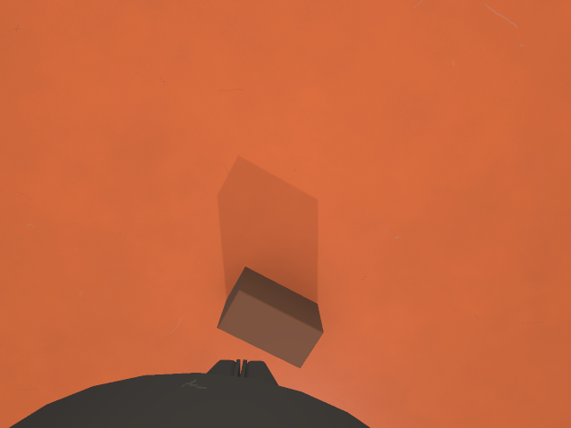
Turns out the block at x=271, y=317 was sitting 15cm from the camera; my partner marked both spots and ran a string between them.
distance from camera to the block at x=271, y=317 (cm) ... 15
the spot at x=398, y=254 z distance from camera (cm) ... 17.3
